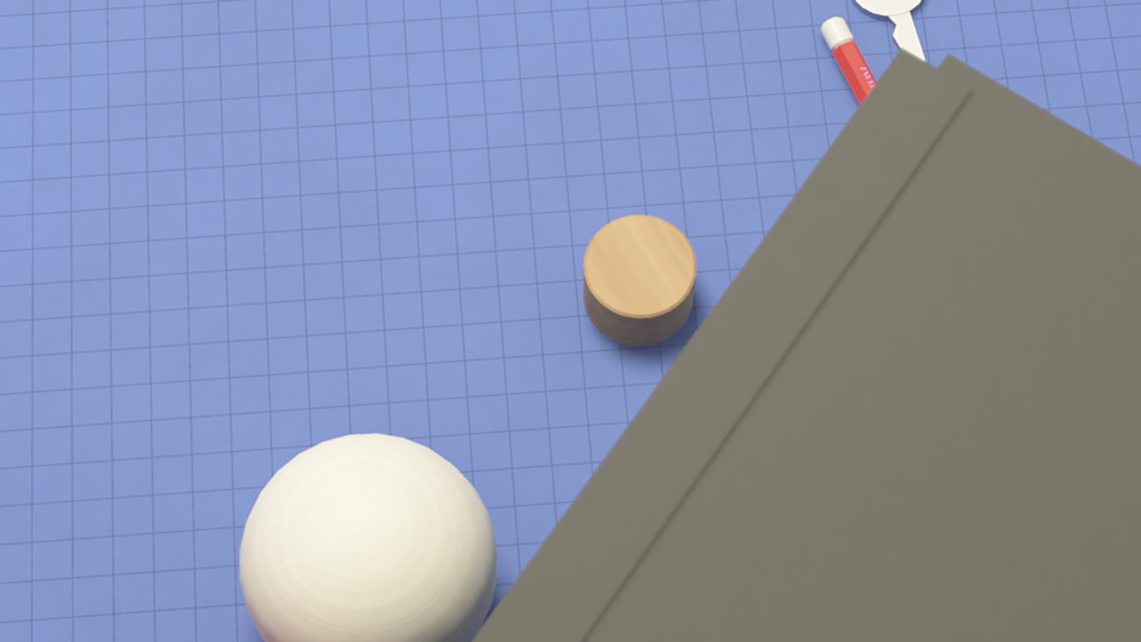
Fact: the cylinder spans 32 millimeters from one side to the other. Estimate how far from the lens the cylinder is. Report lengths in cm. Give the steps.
Real size ≈ 3.2 cm (from the question)
Endpoints: (584, 279), (695, 282)
Size in the image = sqrt((695 - 584)^2 + (282 - 279)^2) = 111 px
Focal length ≈ 2520 px
Depth = focal length * real size / size in the image = 2520 * 3.2 / 111 = 72.6 cm
